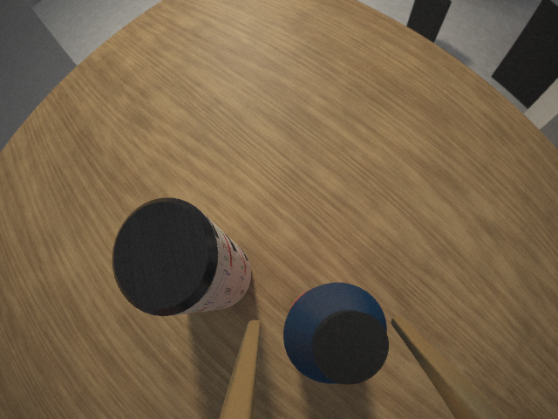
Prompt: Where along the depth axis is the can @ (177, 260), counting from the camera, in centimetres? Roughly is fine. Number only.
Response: 14

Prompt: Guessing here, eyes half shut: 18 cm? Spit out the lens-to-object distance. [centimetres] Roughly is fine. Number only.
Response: 14

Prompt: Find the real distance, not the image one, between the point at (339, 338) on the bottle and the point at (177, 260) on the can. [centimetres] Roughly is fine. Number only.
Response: 9

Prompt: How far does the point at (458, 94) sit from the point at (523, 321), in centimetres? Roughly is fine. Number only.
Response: 29

